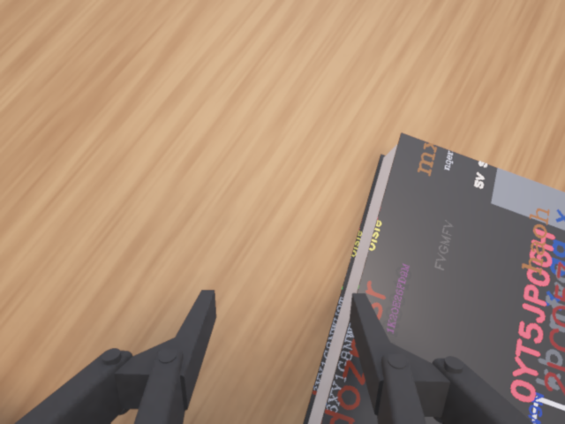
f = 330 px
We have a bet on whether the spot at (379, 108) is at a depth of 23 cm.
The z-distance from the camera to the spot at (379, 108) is 18.7 cm.
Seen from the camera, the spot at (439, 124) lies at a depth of 18.8 cm.
